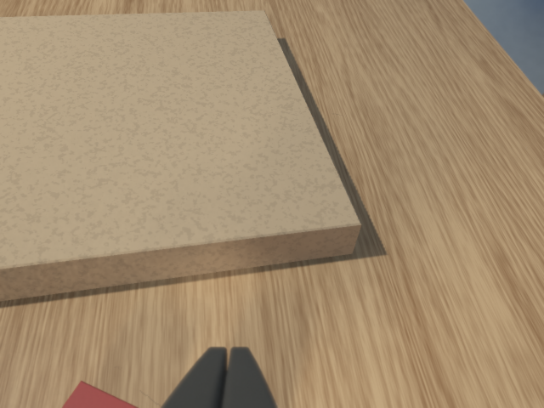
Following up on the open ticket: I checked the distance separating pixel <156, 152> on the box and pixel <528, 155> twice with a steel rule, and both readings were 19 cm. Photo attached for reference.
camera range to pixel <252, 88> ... 25 cm
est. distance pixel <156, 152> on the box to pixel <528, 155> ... 19 cm
